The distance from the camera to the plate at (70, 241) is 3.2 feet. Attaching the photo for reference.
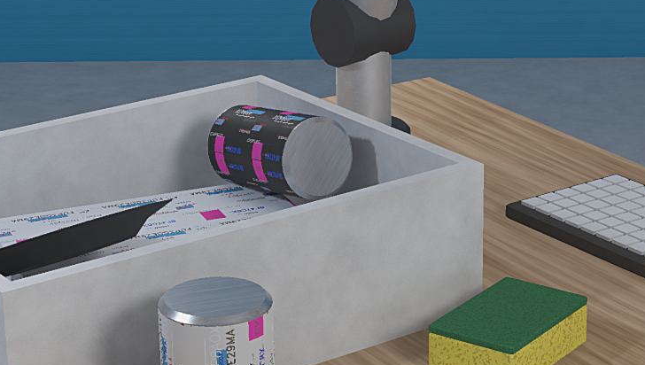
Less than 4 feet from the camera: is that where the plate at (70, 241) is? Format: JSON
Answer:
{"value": true}
